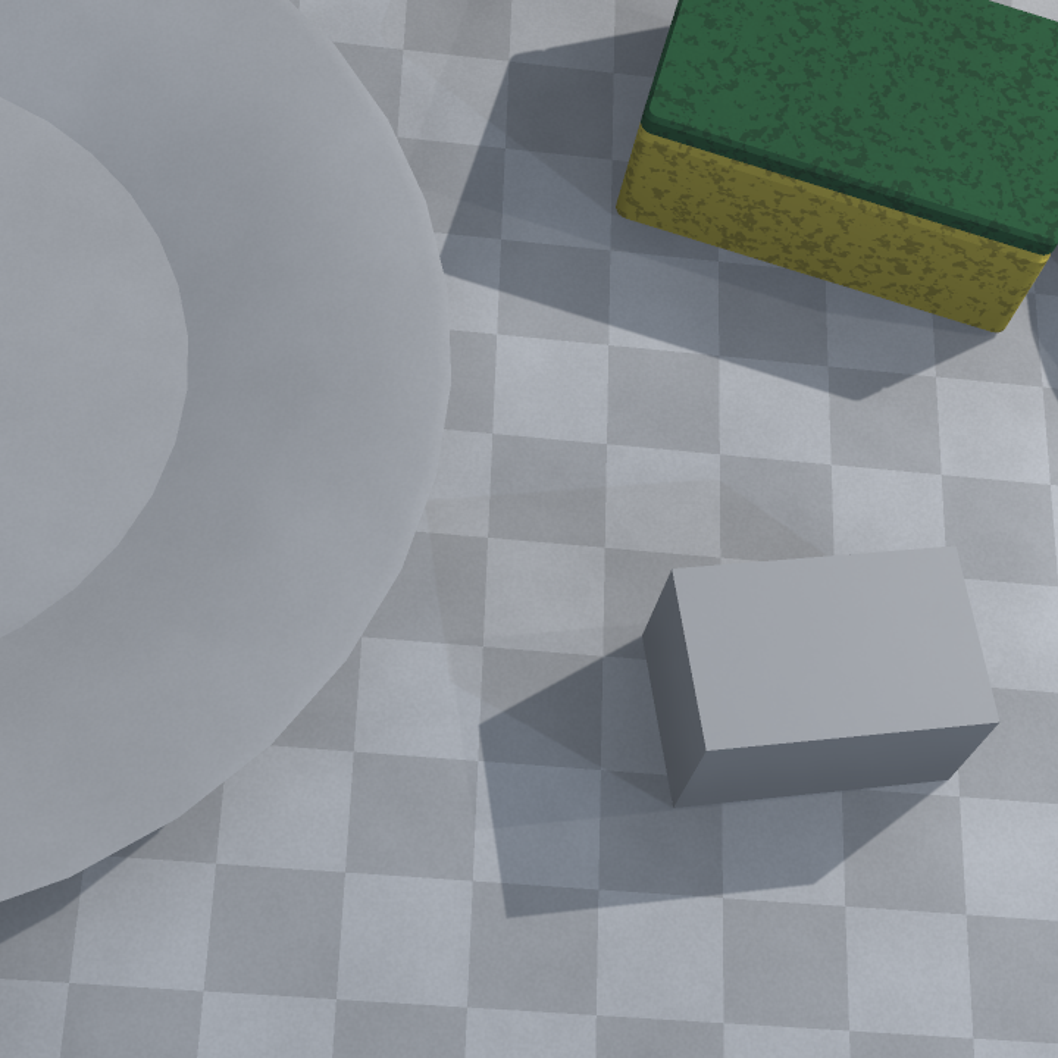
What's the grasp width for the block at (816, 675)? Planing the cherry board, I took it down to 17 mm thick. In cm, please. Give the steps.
Depth ≈ 43.9 cm
Edge pixels: (652, 690), (982, 656)
Size in the image = √((982 − 652)² + (690 − 656)²) = 332 px
Focal length ≈ 2230 px
Real size = depth × size in the image / focal length = 43.9 × 332 / 2230 = 6.5 cm
